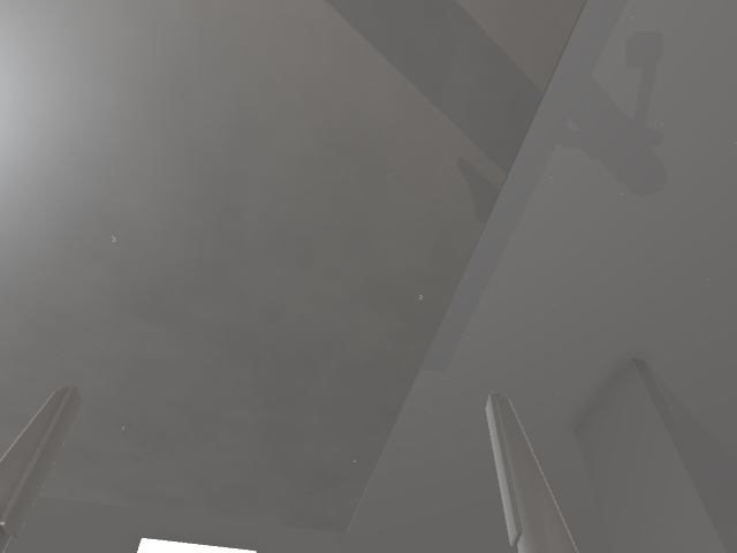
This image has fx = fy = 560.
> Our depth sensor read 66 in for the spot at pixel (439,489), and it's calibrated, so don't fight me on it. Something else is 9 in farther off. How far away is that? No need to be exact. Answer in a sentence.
That would be 75 in.
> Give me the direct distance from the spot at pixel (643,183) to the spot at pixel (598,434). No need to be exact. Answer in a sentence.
It comes to 26 in.
